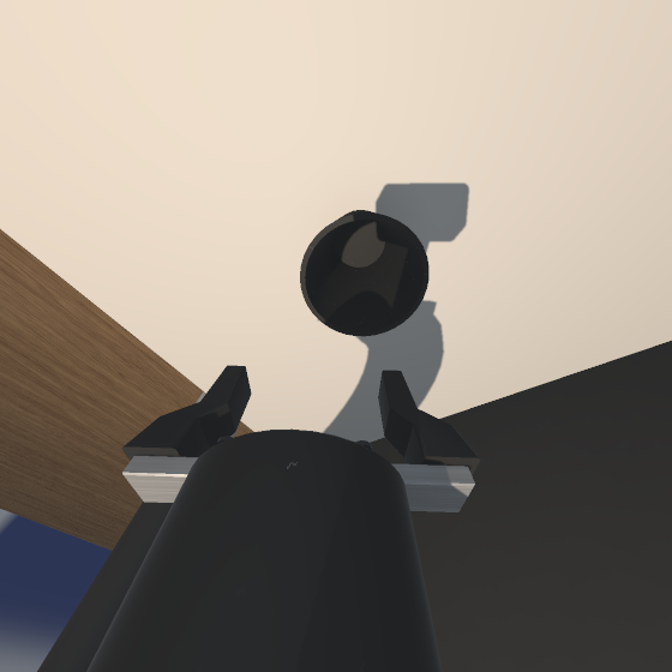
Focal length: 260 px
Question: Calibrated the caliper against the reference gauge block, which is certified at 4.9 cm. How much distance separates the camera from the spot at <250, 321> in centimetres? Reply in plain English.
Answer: 27.9 cm.

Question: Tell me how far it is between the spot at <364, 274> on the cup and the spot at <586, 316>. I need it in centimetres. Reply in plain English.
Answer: ~23 cm

